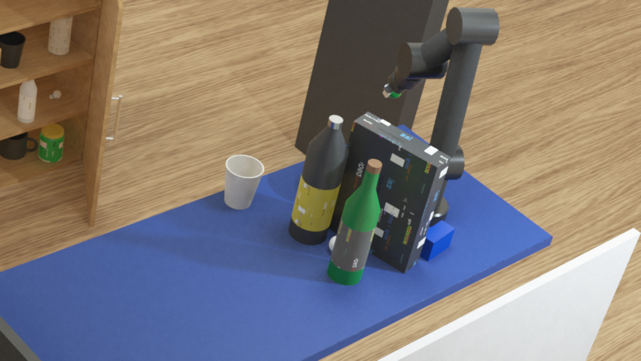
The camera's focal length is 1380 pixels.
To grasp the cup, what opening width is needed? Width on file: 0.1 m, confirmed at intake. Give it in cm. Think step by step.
Physical span ~ 10.0 cm (your figure)
Answer: 10.0 cm
